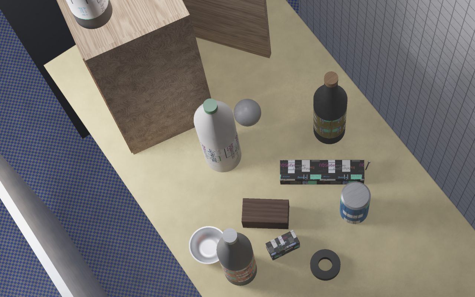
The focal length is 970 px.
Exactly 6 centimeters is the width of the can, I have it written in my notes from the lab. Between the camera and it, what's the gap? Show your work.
Actual size = 6.0 cm, as given
Opposite edges: (340, 201), (369, 203)
Size in the image = sqrt((369 - 340)^2 + (203 - 201)^2) = 29 px
Depth = focal length * actual size / size in the image = 970 * 6.0 / 29 = 200.7 cm
